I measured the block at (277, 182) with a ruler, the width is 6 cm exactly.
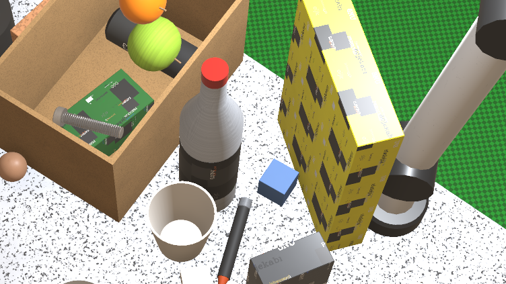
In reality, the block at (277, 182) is 6 cm wide.
